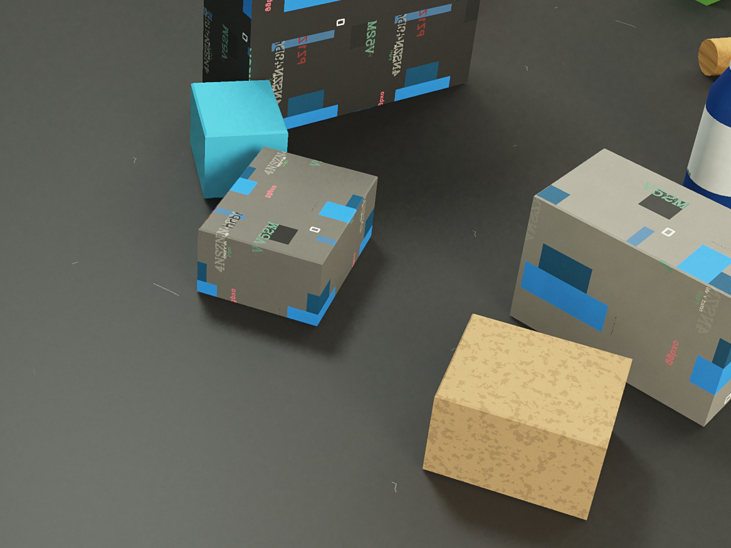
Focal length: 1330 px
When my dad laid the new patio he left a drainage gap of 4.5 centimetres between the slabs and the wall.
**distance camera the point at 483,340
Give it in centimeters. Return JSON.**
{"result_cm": 60}

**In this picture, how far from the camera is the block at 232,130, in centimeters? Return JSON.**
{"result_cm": 72.6}

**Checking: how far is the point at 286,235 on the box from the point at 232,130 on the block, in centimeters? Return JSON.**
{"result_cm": 9.7}

